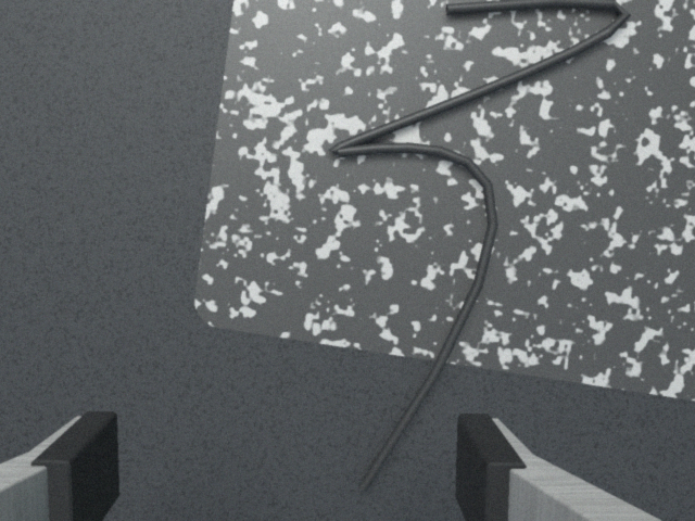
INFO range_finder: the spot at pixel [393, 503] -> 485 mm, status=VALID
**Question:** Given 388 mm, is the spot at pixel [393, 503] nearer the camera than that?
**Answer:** no

